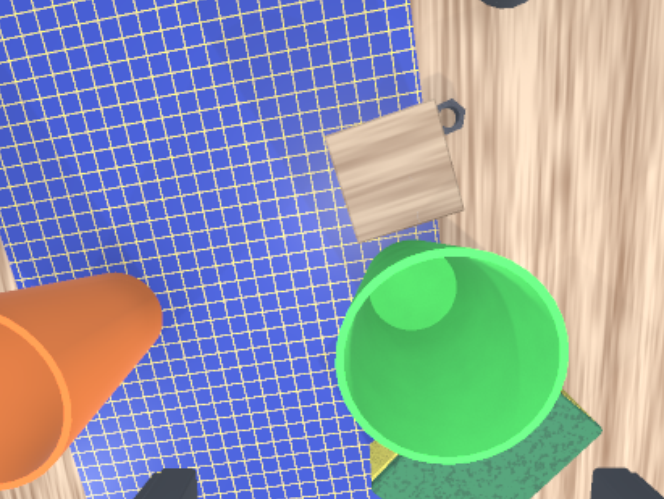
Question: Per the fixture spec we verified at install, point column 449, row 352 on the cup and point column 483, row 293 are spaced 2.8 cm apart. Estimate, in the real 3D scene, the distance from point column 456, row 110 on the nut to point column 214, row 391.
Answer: Measured in 3D, the distance from point column 456, row 110 on the nut to point column 214, row 391 is 16.8 cm.

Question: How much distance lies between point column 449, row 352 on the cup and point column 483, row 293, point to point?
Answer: A straight line from point column 449, row 352 on the cup to point column 483, row 293 would be 2.8 cm long.

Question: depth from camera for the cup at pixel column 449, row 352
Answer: The camera is separated from the cup at pixel column 449, row 352 by 16.7 cm.

